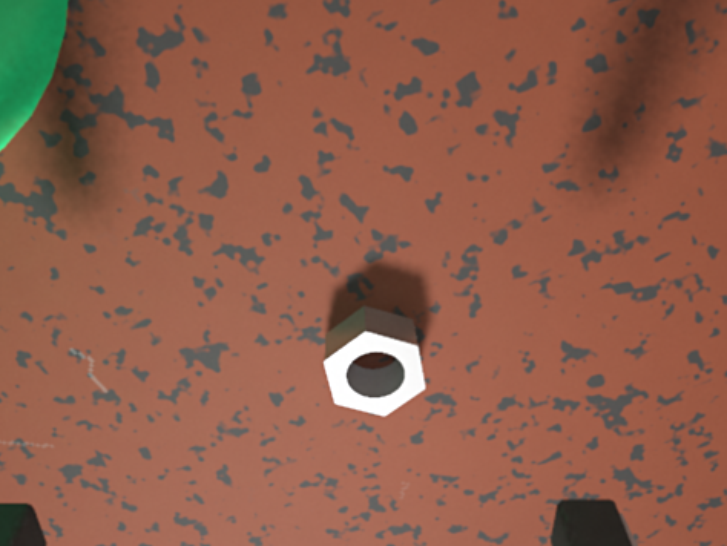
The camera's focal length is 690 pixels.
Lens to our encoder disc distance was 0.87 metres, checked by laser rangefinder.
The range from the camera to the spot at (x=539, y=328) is 0.13 metres.
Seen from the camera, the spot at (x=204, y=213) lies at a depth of 0.11 metres.
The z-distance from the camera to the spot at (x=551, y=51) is 0.1 metres.
